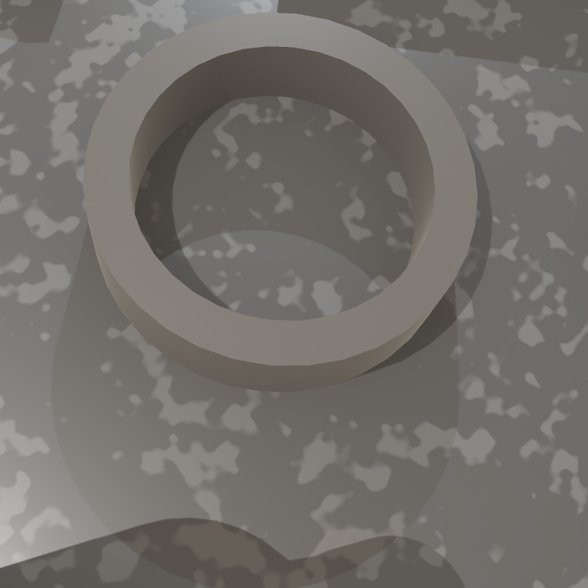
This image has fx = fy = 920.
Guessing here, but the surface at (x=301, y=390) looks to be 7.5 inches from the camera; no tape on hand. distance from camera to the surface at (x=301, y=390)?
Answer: 9.2 inches
